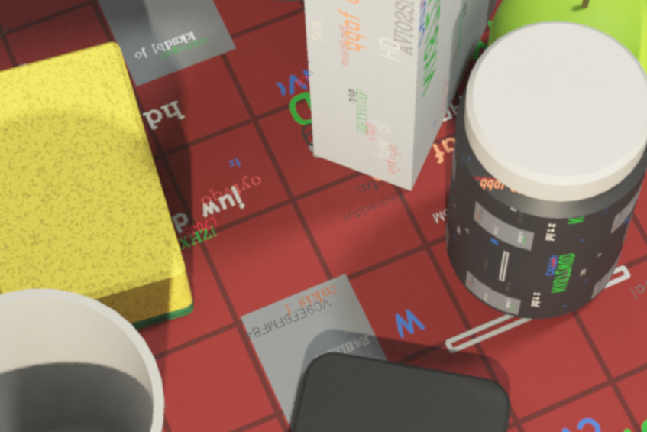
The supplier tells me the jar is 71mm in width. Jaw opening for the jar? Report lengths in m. 0.071 m
